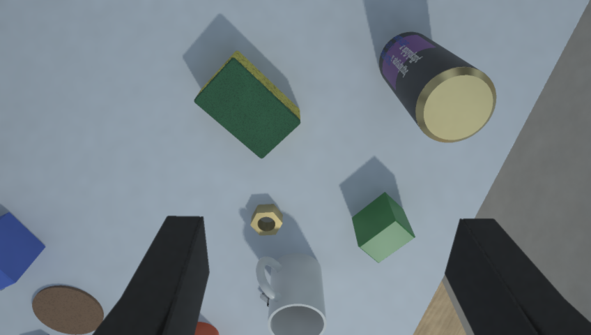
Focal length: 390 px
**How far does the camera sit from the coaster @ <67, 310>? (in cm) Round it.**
About 53cm

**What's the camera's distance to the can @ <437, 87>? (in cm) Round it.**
About 25cm

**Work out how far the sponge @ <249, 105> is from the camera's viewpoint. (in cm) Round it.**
About 36cm

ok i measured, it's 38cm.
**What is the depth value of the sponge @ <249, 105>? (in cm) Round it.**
38cm

